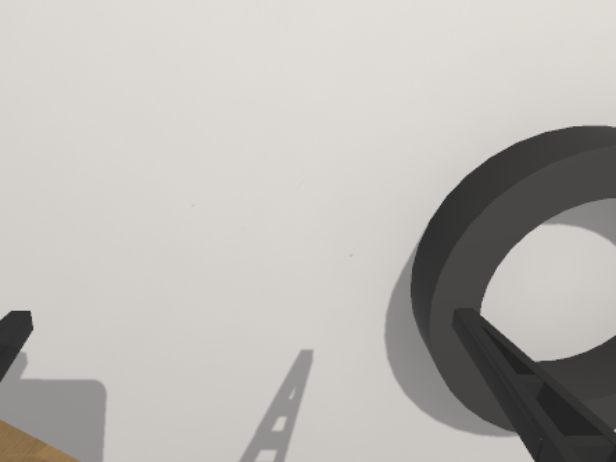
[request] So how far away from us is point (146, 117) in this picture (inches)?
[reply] approximately 7 inches
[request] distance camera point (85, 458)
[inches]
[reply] approximately 9 inches
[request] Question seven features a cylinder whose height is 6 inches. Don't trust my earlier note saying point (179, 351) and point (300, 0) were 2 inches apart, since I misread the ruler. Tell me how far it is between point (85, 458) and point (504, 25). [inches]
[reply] approximately 9 inches
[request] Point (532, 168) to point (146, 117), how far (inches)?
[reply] approximately 5 inches
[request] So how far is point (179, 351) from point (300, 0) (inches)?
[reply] approximately 5 inches
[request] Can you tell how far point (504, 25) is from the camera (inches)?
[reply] approximately 7 inches
